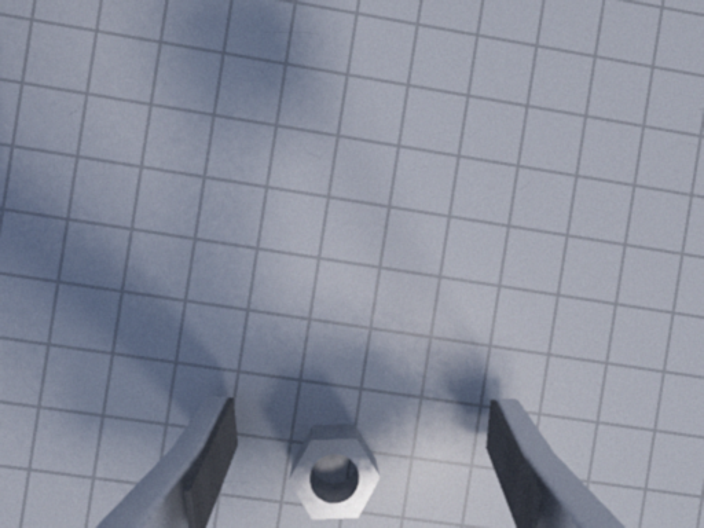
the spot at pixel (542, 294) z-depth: 16.3cm
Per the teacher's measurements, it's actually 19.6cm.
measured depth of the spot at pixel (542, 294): 19.6cm
